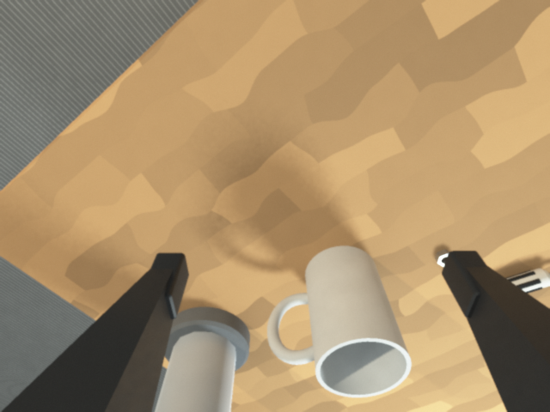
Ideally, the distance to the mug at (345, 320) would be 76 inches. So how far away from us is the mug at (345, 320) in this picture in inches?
The camera is separated from the mug at (345, 320) by 9.7 inches.
